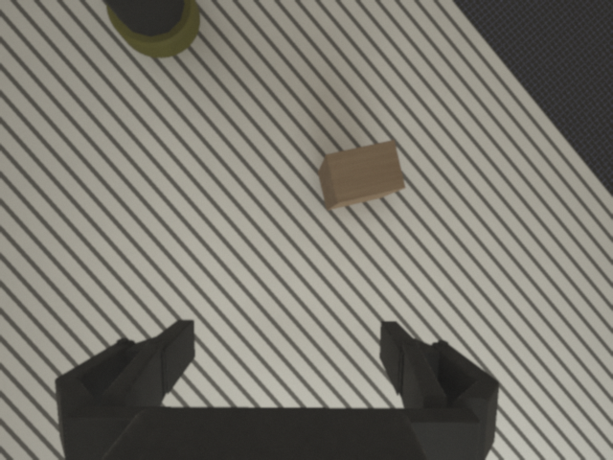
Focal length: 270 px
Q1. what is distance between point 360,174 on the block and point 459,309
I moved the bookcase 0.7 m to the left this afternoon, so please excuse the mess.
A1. 0.208 m.

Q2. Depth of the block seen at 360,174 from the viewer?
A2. 0.239 m.

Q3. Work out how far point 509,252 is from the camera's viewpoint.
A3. 0.322 m.

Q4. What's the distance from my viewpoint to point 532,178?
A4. 0.325 m.

